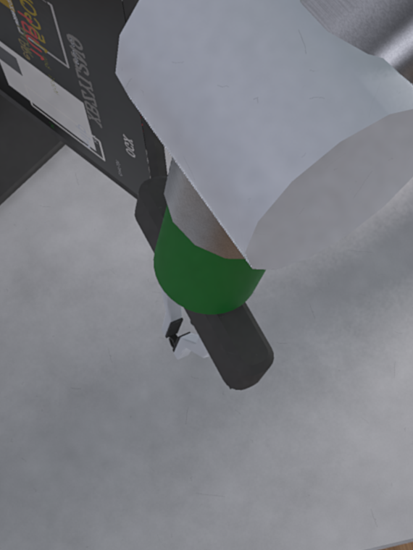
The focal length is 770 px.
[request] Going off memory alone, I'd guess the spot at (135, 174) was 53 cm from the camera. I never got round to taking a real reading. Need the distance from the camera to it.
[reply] around 56 cm
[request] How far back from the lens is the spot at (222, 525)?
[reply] around 63 cm
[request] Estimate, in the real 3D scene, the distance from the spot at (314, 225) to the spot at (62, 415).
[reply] around 42 cm
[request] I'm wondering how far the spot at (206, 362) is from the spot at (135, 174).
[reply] around 20 cm
